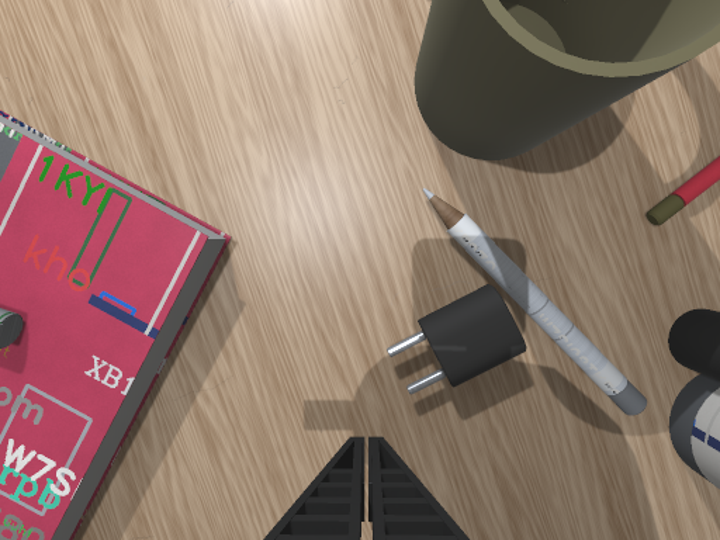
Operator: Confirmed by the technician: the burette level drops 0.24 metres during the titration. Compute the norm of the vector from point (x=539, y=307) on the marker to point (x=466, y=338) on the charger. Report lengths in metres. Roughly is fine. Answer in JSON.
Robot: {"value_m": 0.04}
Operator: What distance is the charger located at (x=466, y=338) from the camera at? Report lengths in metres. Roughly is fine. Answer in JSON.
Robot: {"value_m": 0.19}
